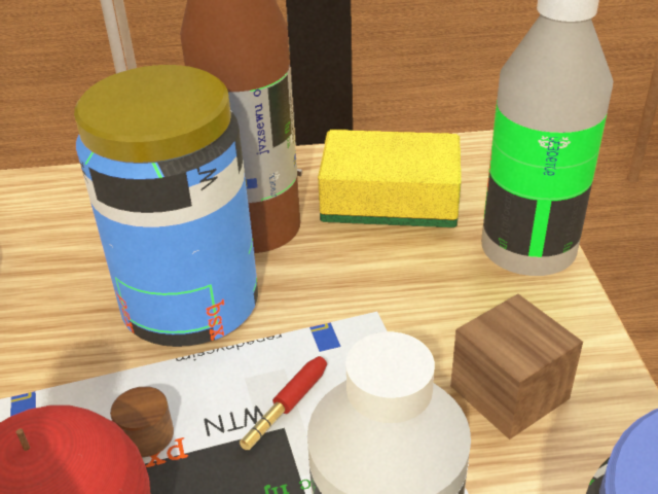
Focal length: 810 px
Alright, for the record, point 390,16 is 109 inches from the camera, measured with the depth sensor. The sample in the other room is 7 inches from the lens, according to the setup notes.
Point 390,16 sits 109 inches from the camera.
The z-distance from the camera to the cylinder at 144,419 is 15 inches.
